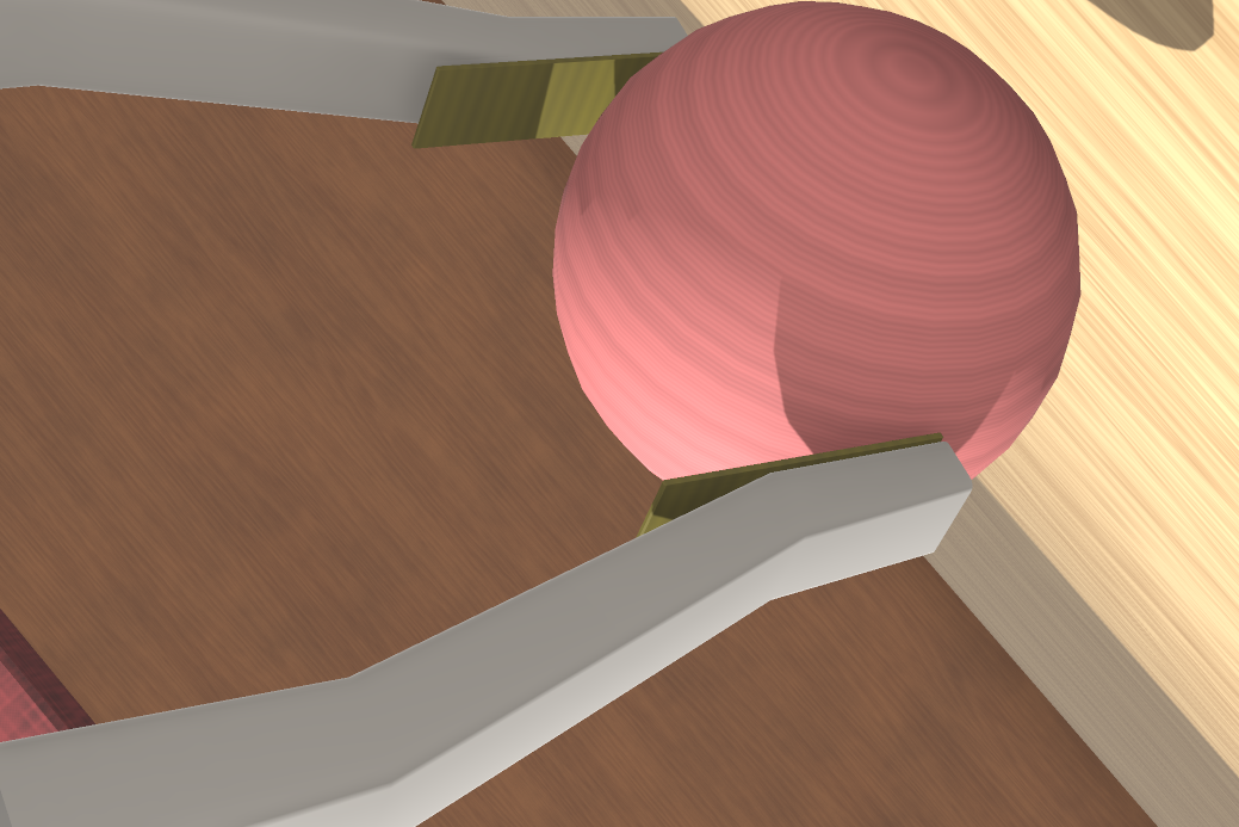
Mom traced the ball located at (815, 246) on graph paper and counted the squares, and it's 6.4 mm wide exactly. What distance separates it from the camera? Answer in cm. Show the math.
6.4 mm can't be right, so I'll go by the picture.
Real span ≈ 6.4 cm
Endpoints: (555, 240), (1078, 240)
Span in the image = 1078 - 555 = 523 px
Focal length ≈ 2390 px
Depth = focal length * real span / span in the image = 2390 * 6.4 / 523 = 29.2 cm
